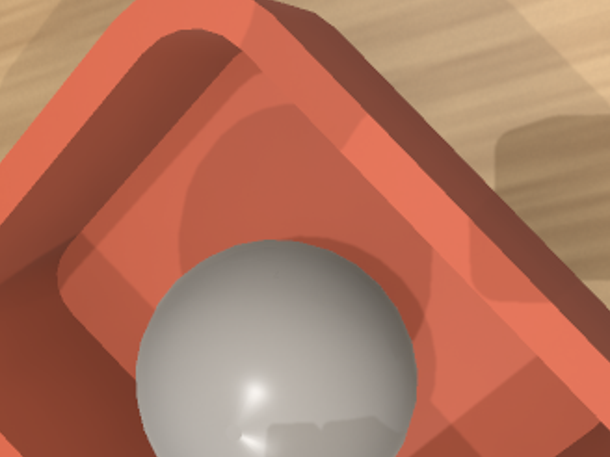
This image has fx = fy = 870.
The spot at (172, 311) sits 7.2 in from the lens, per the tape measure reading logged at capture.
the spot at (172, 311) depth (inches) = 7.2
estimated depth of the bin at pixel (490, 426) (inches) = 8.8
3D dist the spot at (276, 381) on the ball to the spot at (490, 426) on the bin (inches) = 3.1
